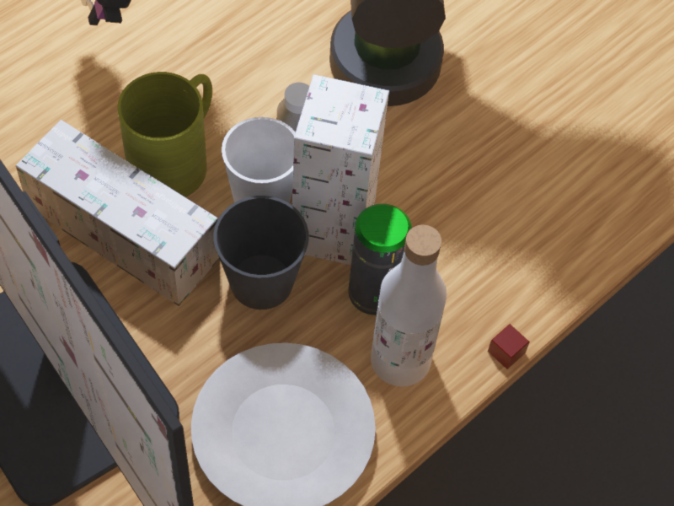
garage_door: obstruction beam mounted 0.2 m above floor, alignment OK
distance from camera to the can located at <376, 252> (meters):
1.3
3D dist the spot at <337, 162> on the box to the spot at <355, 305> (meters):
0.2
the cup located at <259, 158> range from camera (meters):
1.4
